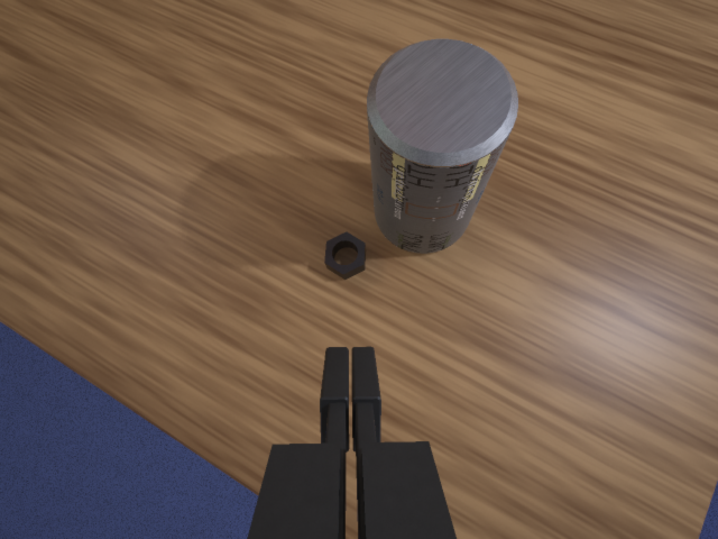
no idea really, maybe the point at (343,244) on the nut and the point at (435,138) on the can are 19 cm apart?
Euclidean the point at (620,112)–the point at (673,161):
5 cm
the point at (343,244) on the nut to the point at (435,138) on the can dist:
12.5 cm
